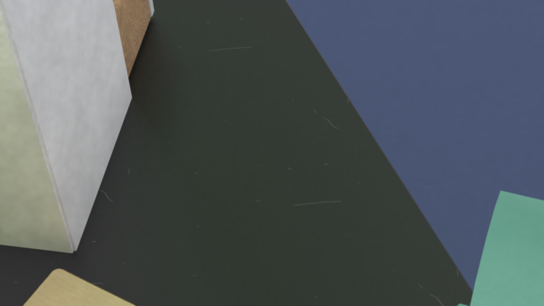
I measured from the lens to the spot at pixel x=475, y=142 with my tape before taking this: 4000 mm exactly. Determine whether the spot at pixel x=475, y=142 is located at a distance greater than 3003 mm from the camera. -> Yes.
